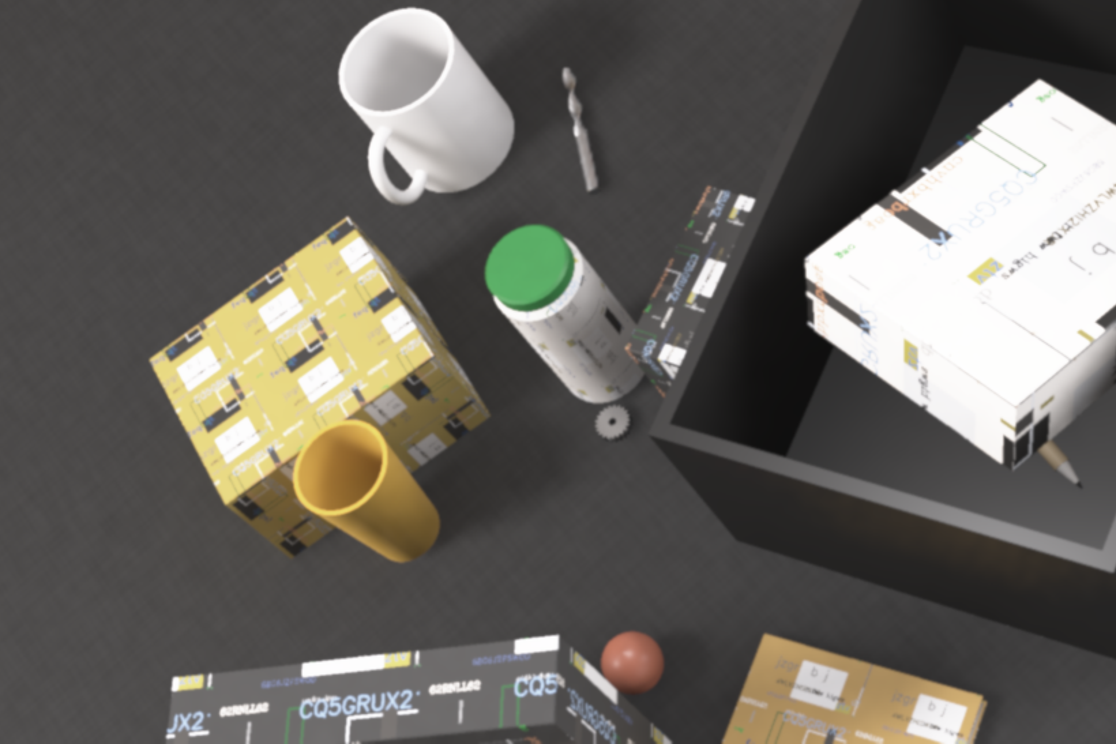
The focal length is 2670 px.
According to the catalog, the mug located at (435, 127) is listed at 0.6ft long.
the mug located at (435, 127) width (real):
0.4ft.
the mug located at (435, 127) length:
0.6ft.
